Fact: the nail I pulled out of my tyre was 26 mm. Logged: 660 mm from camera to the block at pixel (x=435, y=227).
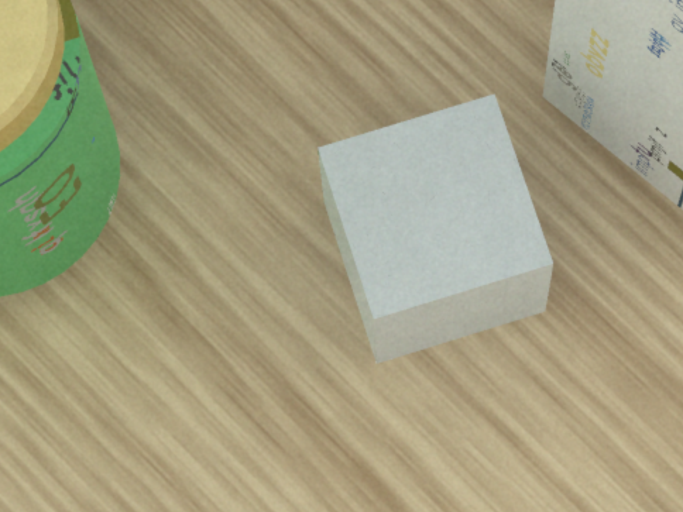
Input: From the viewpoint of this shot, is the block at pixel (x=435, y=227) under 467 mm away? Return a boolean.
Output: False
